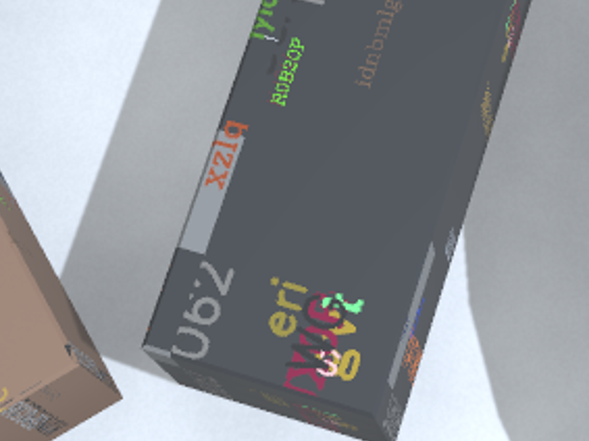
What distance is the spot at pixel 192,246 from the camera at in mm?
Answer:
340 millimetres
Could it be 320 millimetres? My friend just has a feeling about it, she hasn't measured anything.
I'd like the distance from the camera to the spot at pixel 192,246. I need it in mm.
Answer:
340 millimetres
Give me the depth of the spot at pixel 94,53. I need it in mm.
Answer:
393 millimetres
